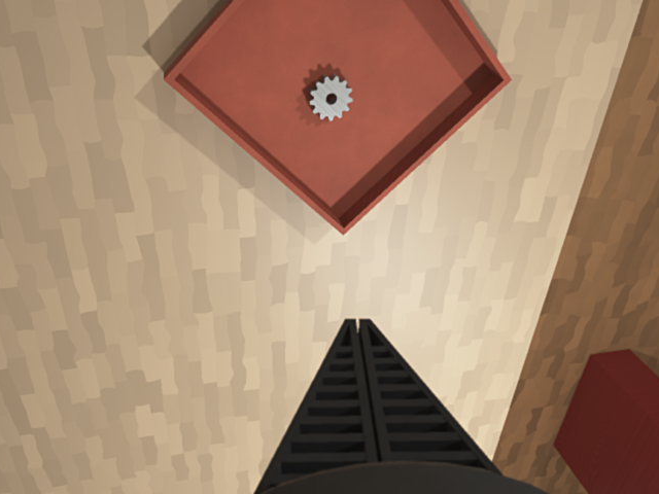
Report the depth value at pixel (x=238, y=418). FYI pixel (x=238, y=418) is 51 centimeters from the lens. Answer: 51 centimeters
